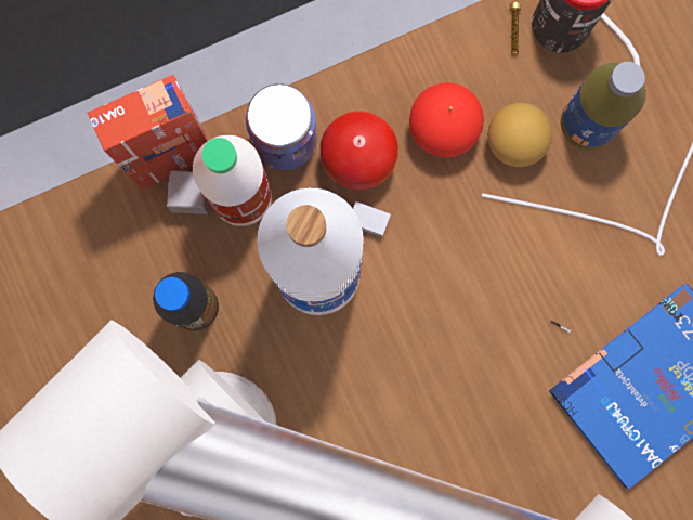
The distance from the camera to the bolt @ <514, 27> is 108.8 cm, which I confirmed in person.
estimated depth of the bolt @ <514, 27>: 108.8 cm.
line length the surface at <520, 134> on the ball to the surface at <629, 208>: 15.6 cm.
